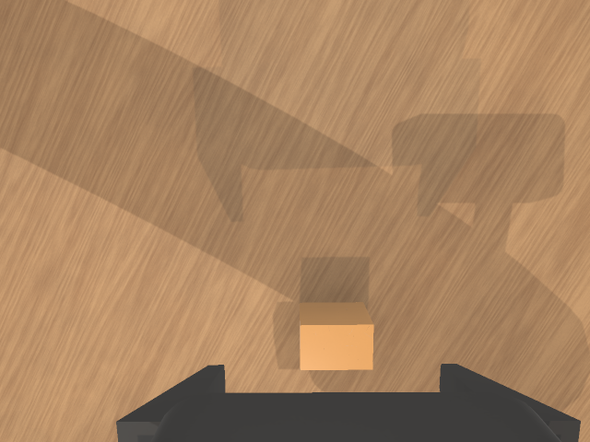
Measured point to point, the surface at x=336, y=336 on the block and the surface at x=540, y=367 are 120 mm apart.
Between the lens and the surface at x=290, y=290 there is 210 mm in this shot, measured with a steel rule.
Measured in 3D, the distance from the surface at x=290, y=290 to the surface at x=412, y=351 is 73 mm.
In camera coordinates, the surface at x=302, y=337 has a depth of 184 mm.
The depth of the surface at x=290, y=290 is 210 mm.
